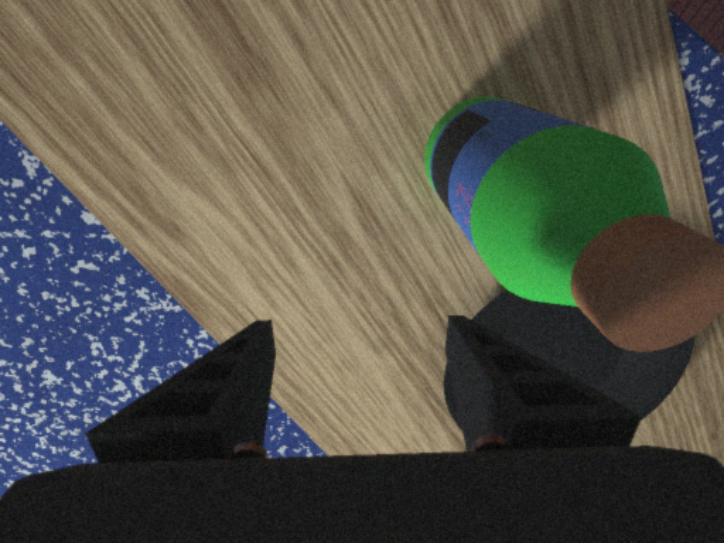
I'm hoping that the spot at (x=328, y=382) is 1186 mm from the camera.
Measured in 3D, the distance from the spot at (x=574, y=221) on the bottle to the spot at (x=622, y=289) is 23 mm.
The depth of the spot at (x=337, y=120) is 207 mm.
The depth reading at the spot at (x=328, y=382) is 285 mm.
